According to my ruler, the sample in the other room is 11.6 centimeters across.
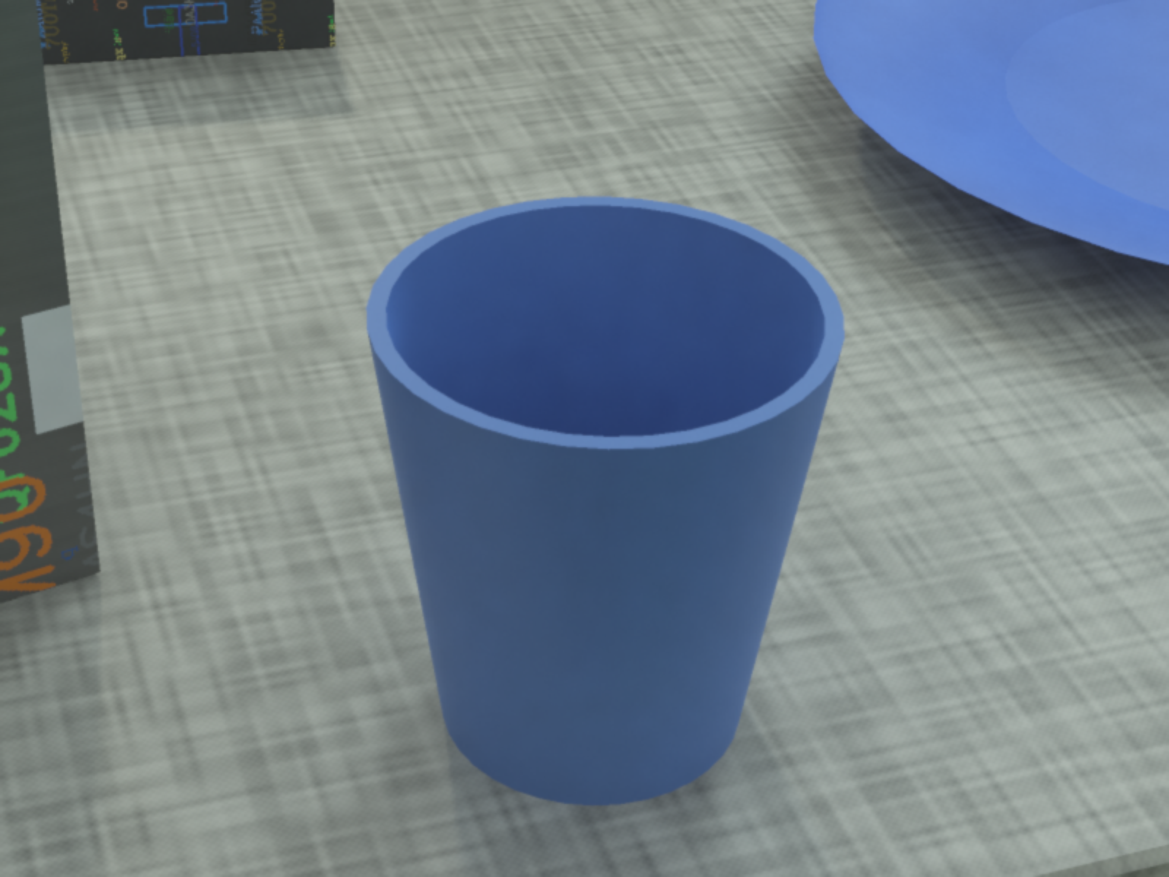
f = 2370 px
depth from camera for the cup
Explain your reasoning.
Actual size ≈ 6.4 cm
Edge pixels: (389, 440), (785, 549)
Size in pixels = sqrt((785 - 389)^2 + (549 - 440)^2) = 411 px
Depth = focal length * actual size / size in pixels = 2370 * 6.4 / 411 = 36.9 cm
